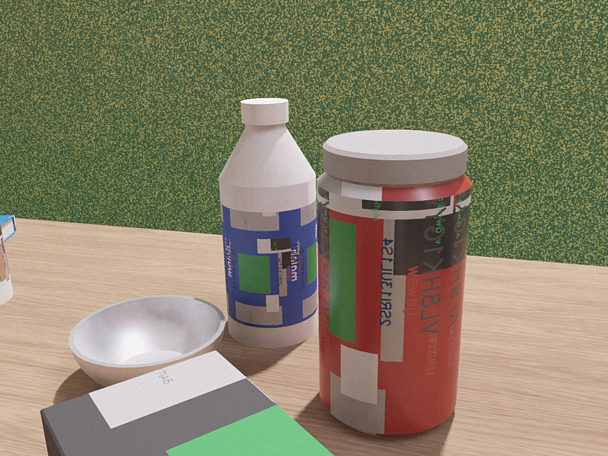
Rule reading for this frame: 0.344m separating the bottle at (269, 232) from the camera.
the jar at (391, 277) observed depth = 0.256m.
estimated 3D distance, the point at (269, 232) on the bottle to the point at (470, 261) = 0.215m.
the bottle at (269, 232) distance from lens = 0.344m.
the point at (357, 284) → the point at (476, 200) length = 0.472m.
